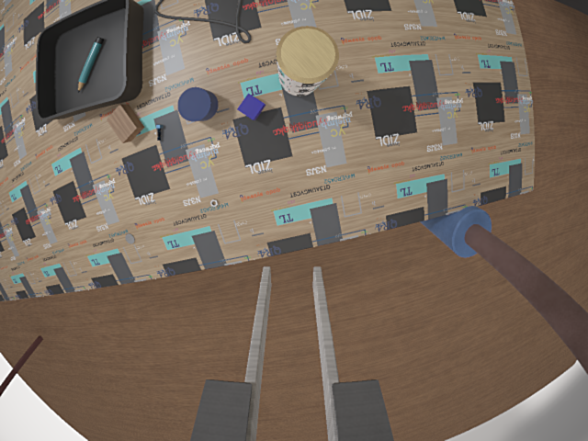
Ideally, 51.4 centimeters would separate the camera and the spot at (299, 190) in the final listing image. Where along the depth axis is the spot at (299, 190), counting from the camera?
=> 37.5 centimeters
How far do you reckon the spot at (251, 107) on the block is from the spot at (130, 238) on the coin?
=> 28.6 centimeters
